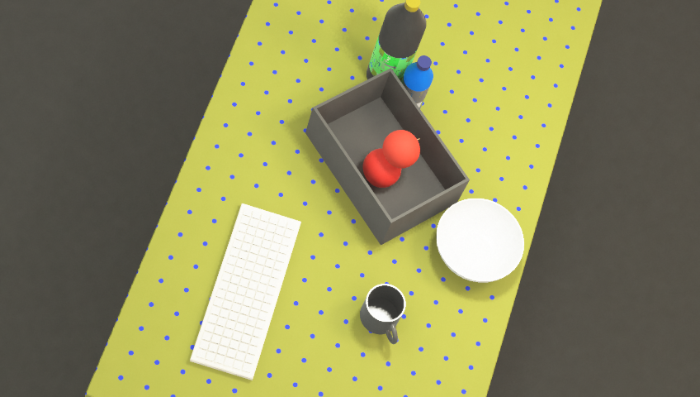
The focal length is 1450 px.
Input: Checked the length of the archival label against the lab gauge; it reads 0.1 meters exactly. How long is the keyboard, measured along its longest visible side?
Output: About 0.35 meters.
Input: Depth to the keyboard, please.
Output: Roughly 2.96 meters from the viewpoint.
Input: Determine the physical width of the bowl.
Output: Maybe 0.18 meters.
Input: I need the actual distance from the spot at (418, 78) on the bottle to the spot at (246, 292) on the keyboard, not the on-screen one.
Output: Close to 0.58 meters.
